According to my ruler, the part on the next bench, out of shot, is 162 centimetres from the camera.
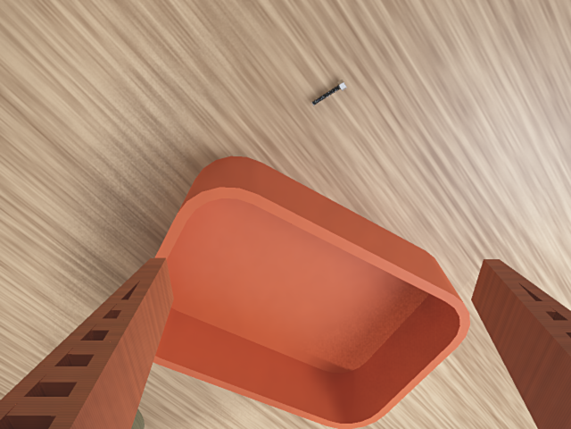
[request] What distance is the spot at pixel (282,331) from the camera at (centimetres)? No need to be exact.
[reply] around 28 centimetres
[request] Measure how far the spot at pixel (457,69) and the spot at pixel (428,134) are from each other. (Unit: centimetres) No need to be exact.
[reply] around 4 centimetres
